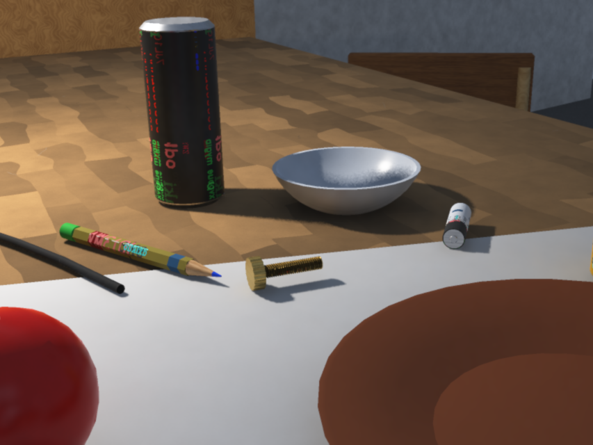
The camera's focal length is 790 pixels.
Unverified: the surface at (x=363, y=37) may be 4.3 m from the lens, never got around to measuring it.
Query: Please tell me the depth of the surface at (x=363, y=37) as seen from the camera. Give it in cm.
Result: Its depth is about 397 cm.
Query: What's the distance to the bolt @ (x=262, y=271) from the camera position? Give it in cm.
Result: Maybe 43.9 cm.
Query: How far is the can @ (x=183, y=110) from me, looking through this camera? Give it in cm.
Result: About 55.7 cm.
